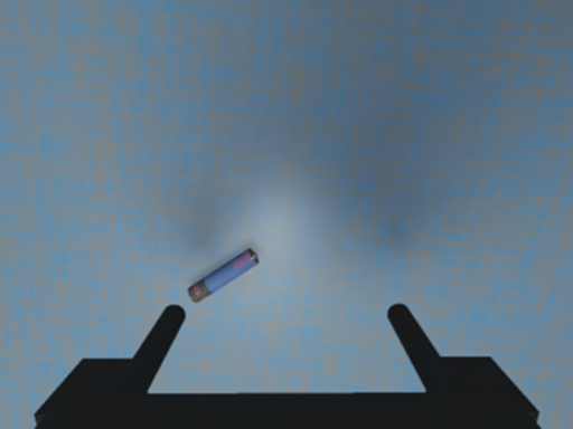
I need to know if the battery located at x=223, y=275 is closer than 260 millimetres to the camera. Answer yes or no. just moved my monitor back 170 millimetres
Yes.
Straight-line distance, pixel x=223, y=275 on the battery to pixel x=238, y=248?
18 millimetres.
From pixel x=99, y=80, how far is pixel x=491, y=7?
196 millimetres.
